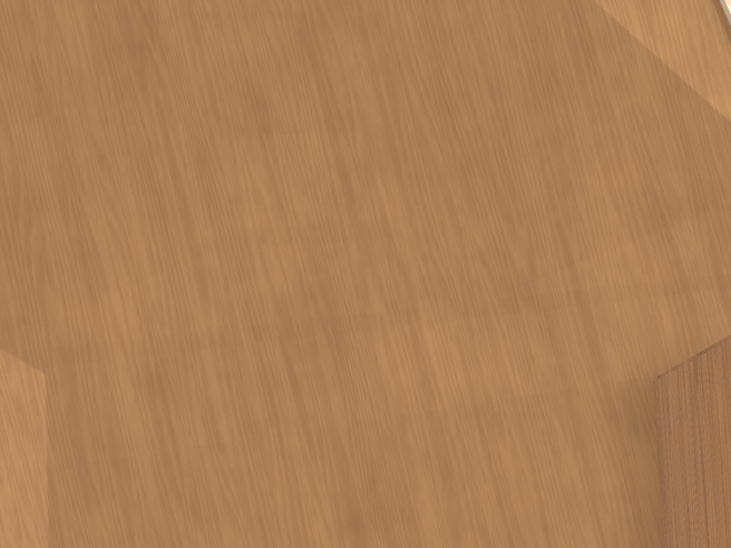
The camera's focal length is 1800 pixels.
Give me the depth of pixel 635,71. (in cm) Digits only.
118
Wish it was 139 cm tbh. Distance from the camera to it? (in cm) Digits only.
118
